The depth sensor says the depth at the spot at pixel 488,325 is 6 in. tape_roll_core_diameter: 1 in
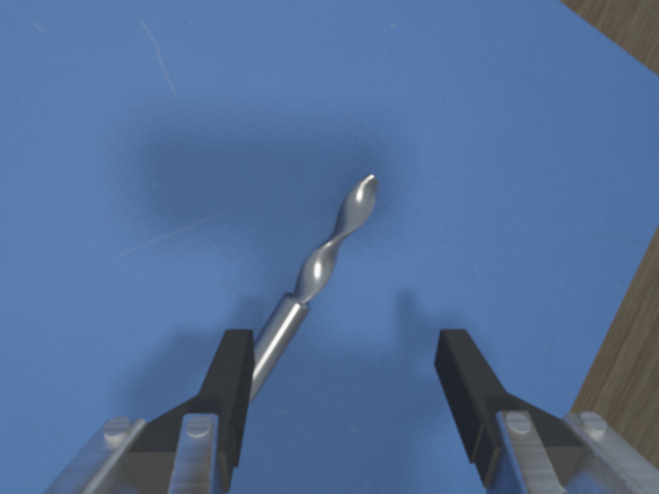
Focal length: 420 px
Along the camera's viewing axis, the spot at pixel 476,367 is 3 in out.
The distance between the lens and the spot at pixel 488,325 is 6 in.
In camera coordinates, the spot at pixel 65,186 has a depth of 4 in.
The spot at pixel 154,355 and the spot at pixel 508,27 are 6 in apart.
